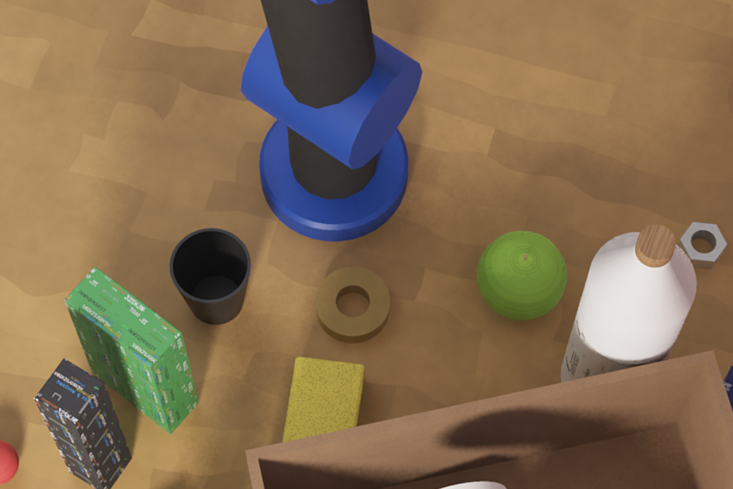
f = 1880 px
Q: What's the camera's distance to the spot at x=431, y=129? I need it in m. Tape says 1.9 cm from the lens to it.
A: I think there's been a mix-up: it looks like 1.85 m, not 1.9 cm.
